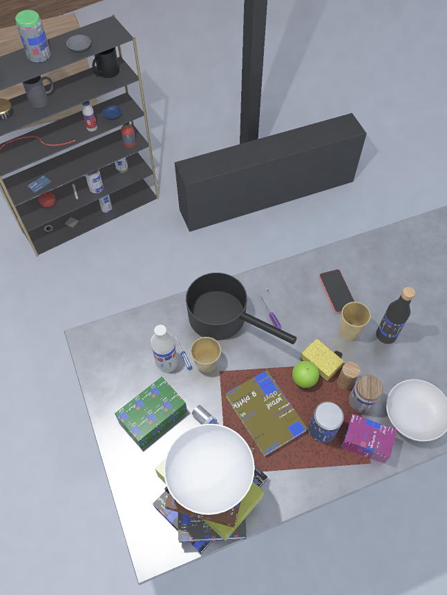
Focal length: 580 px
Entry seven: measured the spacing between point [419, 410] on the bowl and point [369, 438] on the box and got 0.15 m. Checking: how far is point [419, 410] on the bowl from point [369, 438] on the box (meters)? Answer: 0.15 m
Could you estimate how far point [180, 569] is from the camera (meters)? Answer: 1.57 m
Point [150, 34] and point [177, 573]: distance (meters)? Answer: 2.35 m
